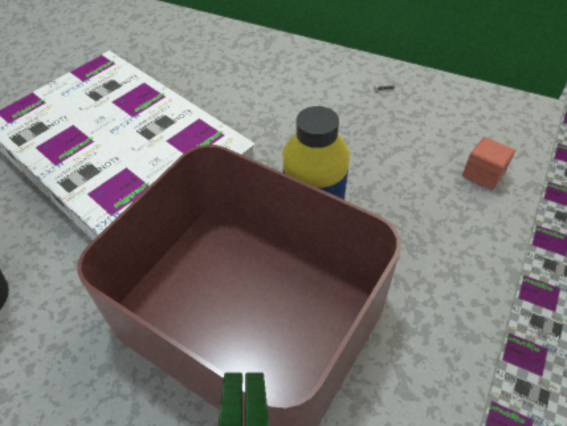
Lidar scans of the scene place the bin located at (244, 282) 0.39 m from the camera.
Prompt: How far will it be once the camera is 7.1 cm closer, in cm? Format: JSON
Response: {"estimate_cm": 31.9}

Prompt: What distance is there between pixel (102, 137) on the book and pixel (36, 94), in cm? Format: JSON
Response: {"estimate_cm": 10.6}

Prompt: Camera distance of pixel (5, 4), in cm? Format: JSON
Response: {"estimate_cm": 67.5}

